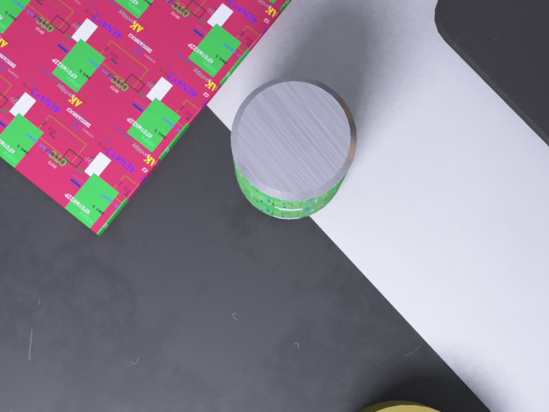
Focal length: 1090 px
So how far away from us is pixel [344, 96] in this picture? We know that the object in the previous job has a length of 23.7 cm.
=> Roughly 75 cm
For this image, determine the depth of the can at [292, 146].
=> Roughly 63.4 cm
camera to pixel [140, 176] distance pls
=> Roughly 73.1 cm
